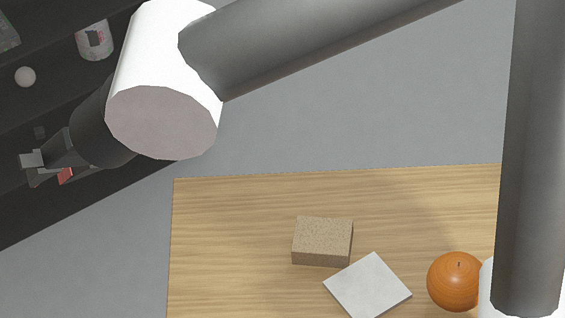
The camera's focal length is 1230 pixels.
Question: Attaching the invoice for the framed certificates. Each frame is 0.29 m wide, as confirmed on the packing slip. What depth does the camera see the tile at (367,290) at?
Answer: About 1.65 m.

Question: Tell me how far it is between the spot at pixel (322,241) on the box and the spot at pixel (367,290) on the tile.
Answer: About 0.09 m.

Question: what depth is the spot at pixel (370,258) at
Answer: About 1.682 m.

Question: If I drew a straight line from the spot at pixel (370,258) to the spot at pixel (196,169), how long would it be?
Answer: About 1.207 m.

